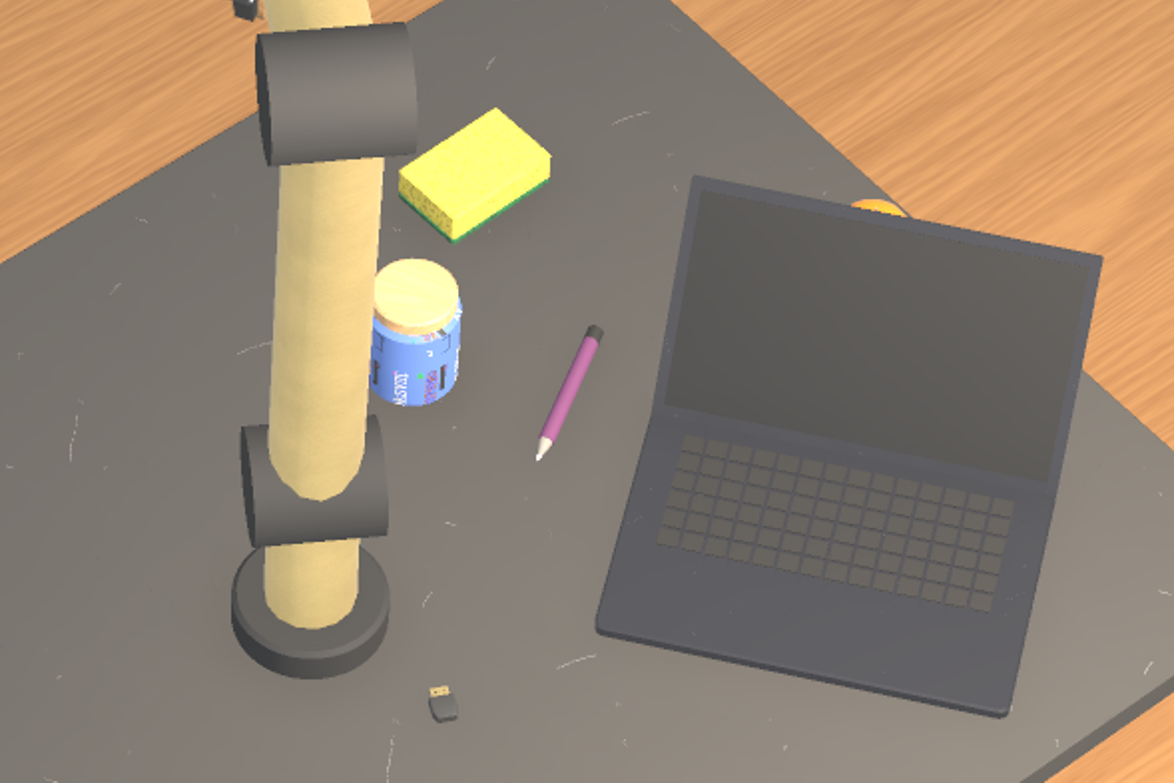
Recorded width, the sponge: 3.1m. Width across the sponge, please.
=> About 0.08m, going by the photo. Is 3.1m a typo?
